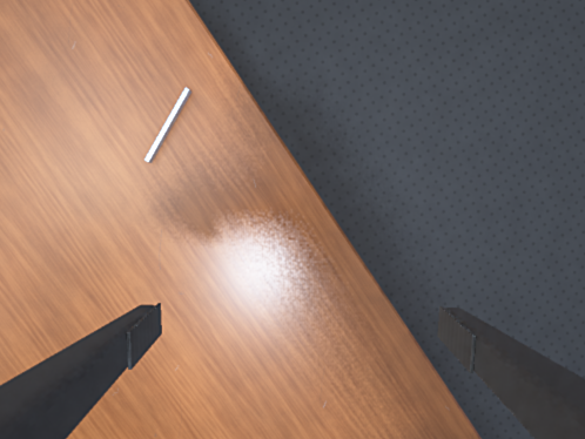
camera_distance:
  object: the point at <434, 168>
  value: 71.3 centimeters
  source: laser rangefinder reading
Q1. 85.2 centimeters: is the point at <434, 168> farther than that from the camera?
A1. no

